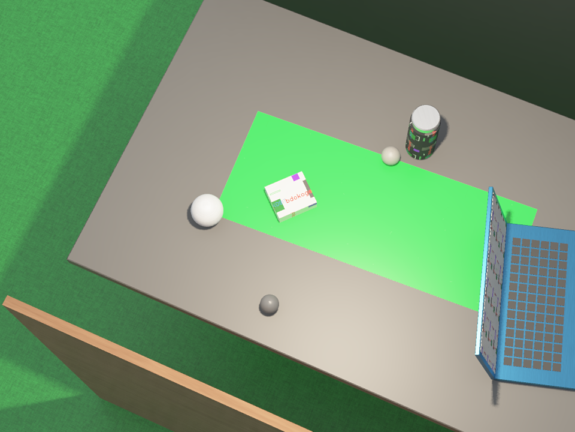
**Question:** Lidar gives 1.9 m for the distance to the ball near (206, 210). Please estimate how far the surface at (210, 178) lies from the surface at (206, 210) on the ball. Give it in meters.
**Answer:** 0.09 m

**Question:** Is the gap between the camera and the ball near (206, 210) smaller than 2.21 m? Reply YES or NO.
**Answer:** YES

